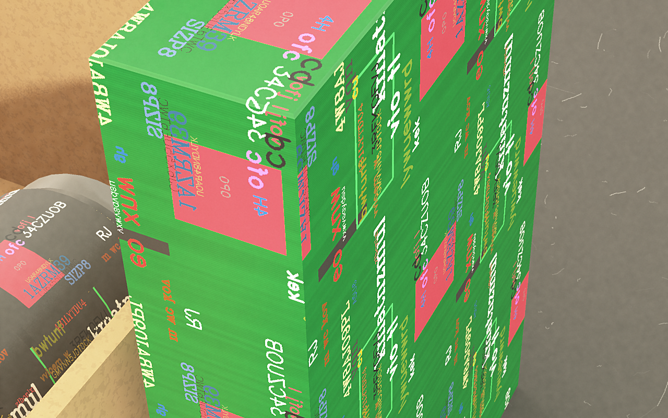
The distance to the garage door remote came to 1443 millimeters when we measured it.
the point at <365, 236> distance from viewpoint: 372 millimeters.
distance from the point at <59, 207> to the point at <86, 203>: 15 millimeters.
